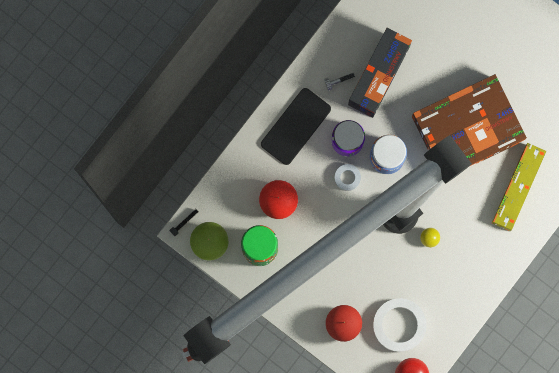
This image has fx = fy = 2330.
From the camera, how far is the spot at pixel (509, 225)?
4.97 m.
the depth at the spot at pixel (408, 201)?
4.36 m.
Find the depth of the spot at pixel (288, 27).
5.81 m.
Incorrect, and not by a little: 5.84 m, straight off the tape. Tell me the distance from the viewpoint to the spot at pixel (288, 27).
5.84 m.
